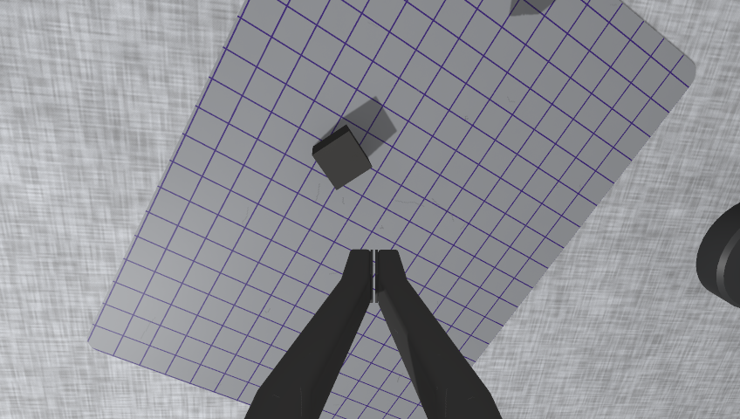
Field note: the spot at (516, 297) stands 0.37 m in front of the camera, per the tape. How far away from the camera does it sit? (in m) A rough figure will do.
0.37 m
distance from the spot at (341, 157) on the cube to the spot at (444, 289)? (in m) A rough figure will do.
0.15 m
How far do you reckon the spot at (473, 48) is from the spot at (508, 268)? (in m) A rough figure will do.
0.18 m
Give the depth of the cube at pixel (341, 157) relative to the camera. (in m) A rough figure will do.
0.28 m
